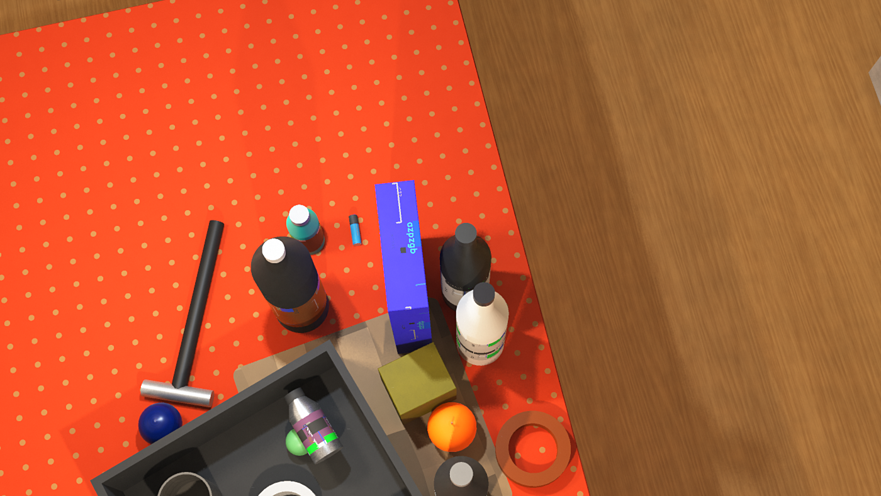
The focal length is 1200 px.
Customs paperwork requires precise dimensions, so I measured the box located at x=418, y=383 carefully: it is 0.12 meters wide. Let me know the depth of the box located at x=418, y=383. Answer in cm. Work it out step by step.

True size = 12.0 cm (as stated)
Edge pixels: (390, 397), (446, 369)
Size in the image = √((446 − 390)² + (397 − 369)²) = 63 px
Distance = focal length × true size ÷ size in the image = 1200 × 12.0 ÷ 63 = 228.6 cm
